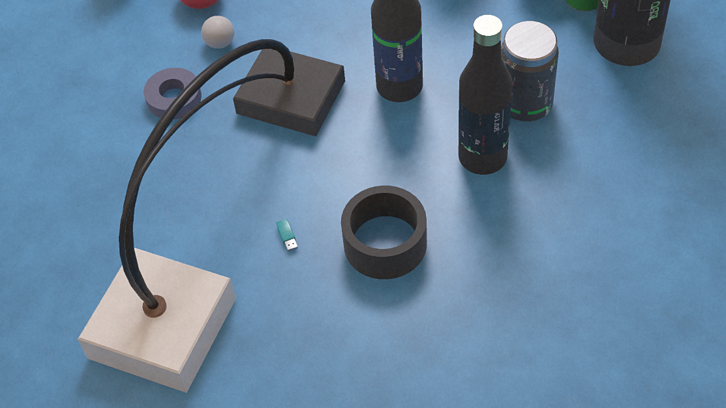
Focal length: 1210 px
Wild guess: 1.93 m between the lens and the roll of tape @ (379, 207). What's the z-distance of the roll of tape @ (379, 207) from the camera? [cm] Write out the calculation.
Real size ≈ 9.3 cm
Edges: (342, 234), (425, 231)
Size in pixels = √((425 − 342)² + (234 − 231)²) = 83 px
Distance = focal length × real size ÷ size in pixels = 1210 × 9.3 ÷ 83 = 135.6 cm
